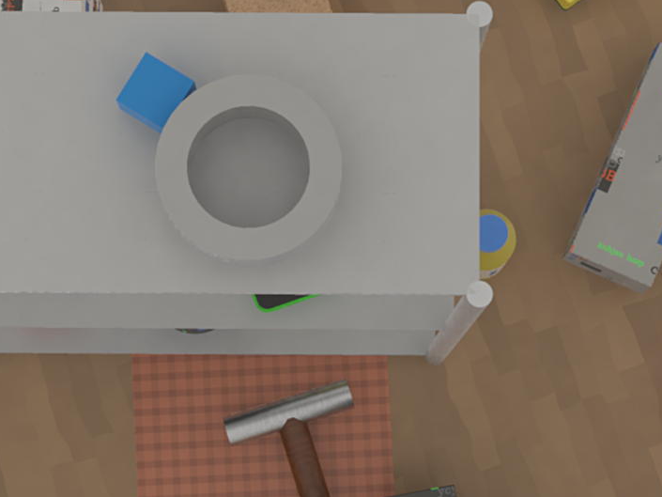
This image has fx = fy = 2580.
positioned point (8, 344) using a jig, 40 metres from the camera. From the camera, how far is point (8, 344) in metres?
It looks closer to 2.21 metres, so I'd double-check that 40 metres.
